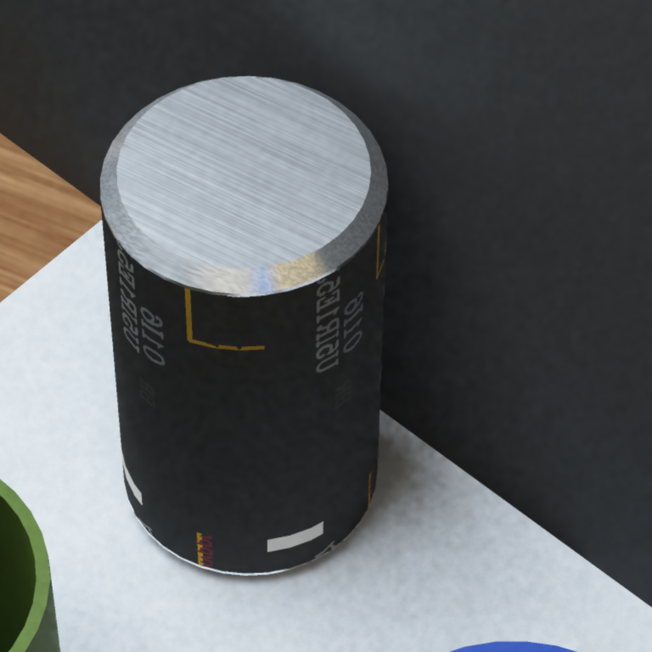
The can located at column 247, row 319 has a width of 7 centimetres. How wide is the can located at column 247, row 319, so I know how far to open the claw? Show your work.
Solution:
Real size ≈ 7.0 cm, as given
There's nothing to calculate: the width is 7.0 cm.
